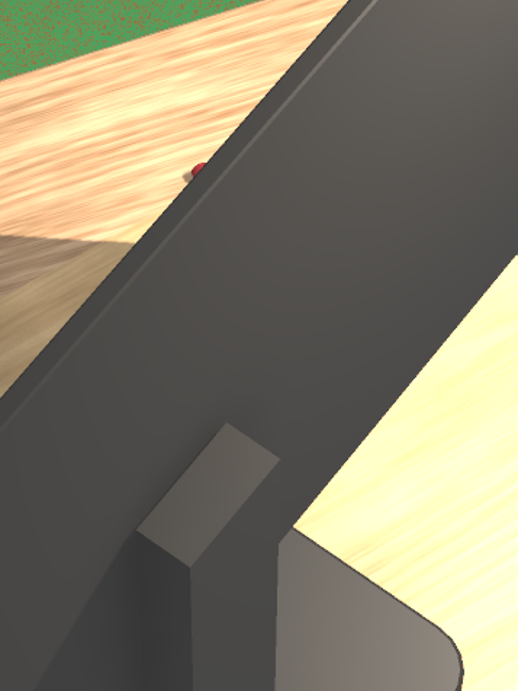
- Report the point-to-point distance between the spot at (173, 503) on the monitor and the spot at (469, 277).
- 0.8 feet
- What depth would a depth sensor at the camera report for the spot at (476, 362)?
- 5.9 feet
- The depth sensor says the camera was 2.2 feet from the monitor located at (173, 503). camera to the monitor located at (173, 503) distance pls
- 2.2 feet
